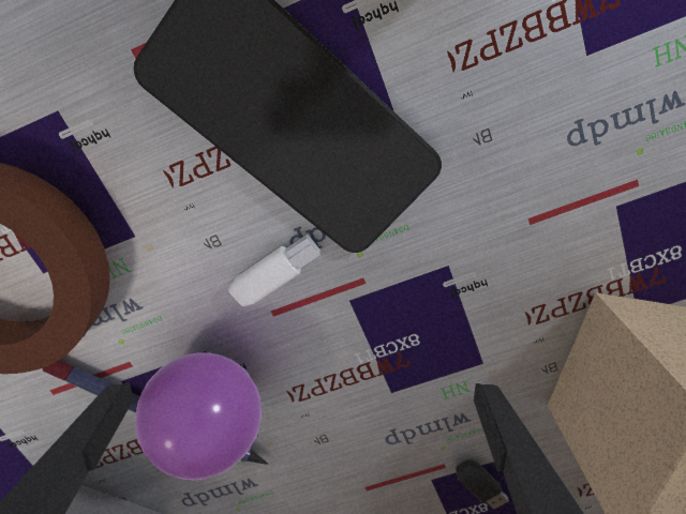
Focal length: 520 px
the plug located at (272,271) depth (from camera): 10.9 inches
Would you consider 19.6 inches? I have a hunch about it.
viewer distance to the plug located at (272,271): 10.9 inches
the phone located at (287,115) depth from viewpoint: 9.7 inches
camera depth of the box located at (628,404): 9.9 inches
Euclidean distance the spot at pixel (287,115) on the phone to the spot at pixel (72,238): 4.8 inches
